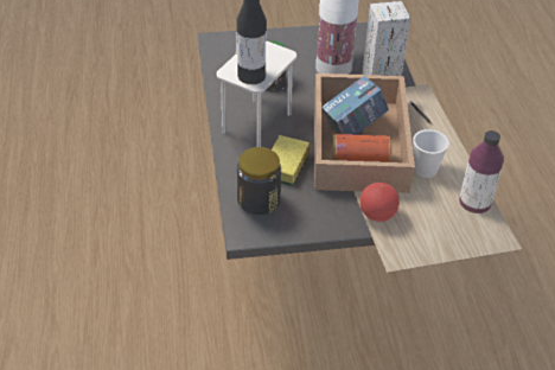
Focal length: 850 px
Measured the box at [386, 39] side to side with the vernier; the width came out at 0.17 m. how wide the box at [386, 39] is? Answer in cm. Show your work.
True size ~ 17.0 cm (your figure)
No estimate is needed, so the answer is 17.0 cm.
